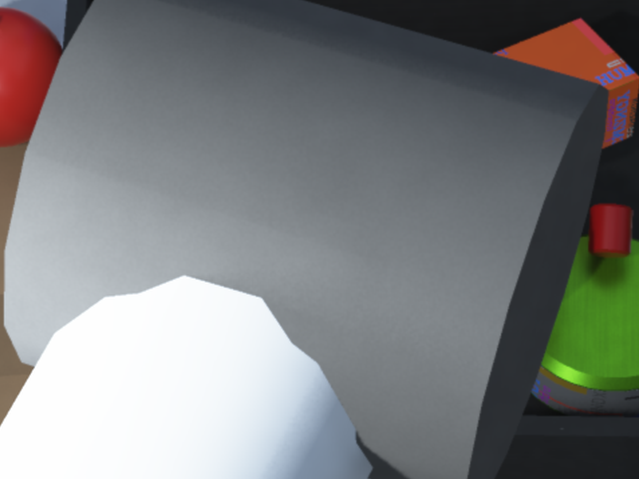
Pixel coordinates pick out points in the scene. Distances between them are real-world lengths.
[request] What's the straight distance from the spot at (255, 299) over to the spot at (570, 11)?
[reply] Estimated: 66.5 centimetres.
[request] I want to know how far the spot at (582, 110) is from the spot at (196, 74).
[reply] Around 8.4 centimetres.
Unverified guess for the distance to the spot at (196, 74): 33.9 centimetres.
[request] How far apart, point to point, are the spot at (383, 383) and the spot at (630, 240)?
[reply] It's about 57.9 centimetres.
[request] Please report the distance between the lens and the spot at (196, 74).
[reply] Somewhere near 52.9 centimetres.
